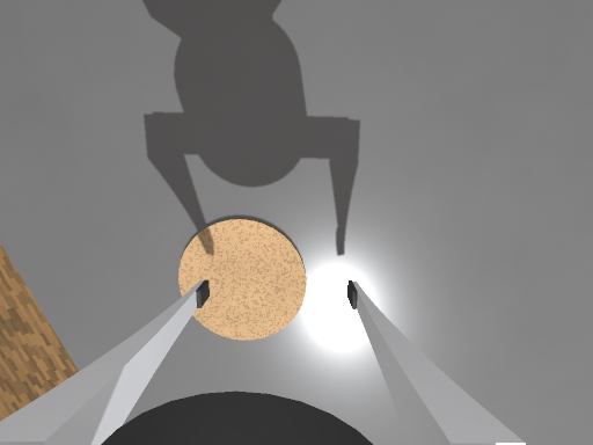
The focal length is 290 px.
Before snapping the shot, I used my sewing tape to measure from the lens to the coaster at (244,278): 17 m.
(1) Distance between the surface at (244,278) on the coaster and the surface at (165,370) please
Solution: ~0.102 m
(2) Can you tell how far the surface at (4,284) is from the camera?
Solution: I'd say 1.036 m.
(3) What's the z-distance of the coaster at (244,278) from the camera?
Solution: Roughly 0.2 m. The 17 m figure must have the wrong number or unit.
